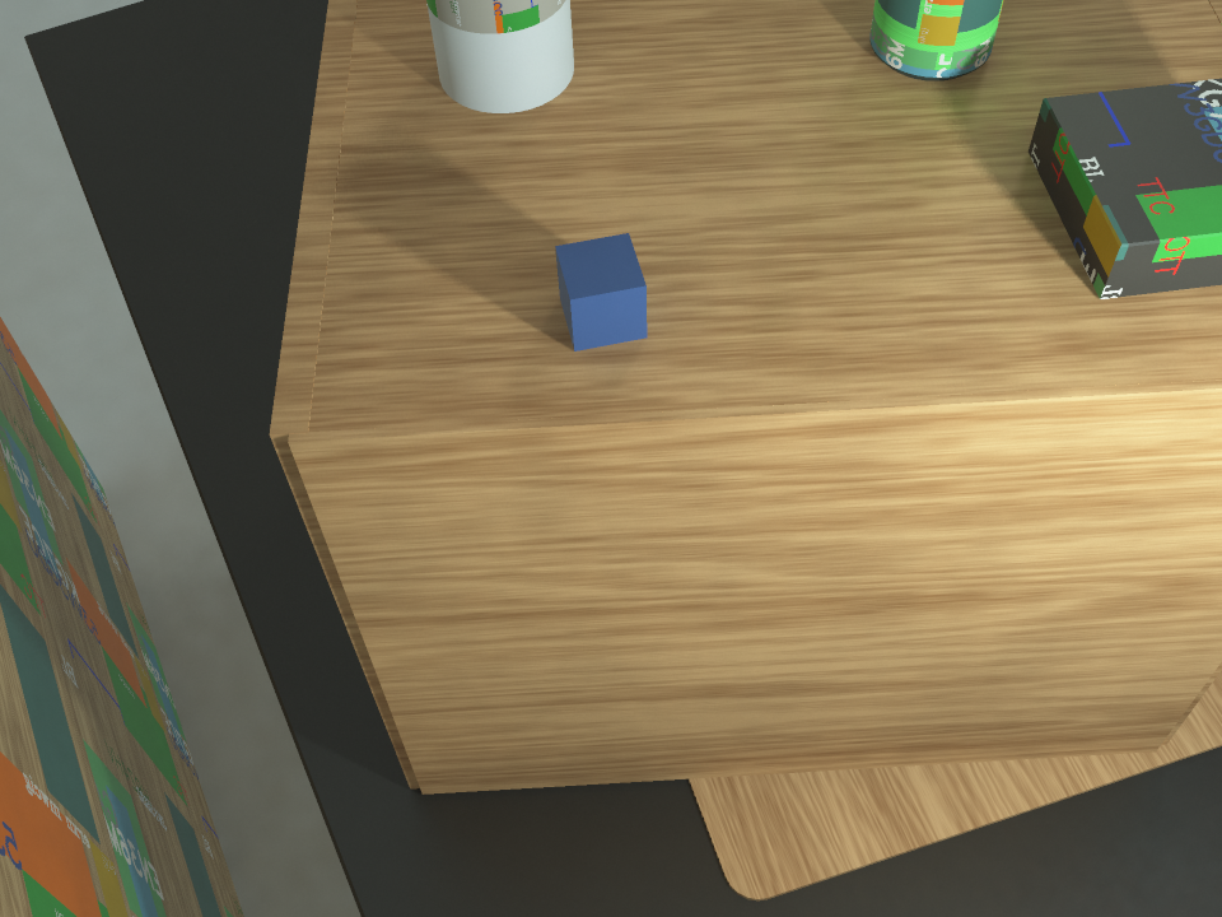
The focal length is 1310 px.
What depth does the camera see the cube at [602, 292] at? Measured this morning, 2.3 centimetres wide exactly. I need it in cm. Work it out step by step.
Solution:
Physical size ≈ 2.3 cm, as given
Endpoints: (560, 299), (645, 284)
Size in pixels = √((645 − 560)² + (299 − 284)²) = 86 px
Depth = focal length × physical size / size in pixels = 1310 × 2.3 / 86 = 35.0 cm
